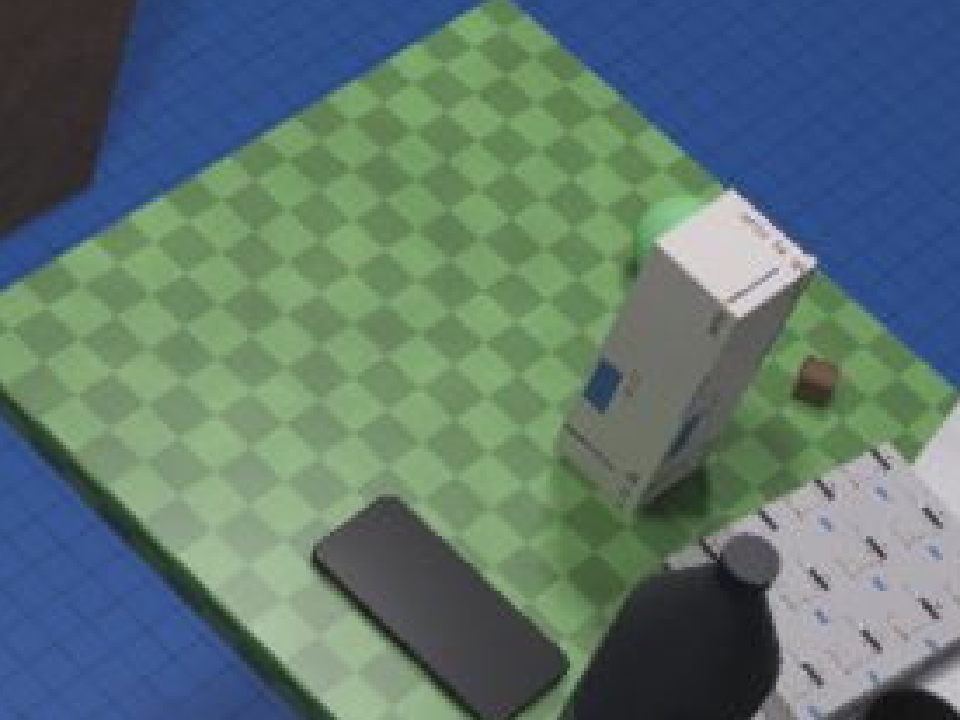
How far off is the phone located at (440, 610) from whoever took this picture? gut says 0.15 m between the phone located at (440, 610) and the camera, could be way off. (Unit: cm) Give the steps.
Physical span ≈ 15.7 cm
Edge pixels: (348, 522), (534, 701)
Span in pixels = √((534 - 348)² + (701 - 522)²) = 258 px
Focal length ≈ 2930 px
Distance from the camera = focal length · physical span / span in pixels = 2930 · 15.7 / 258 = 178.3 cm
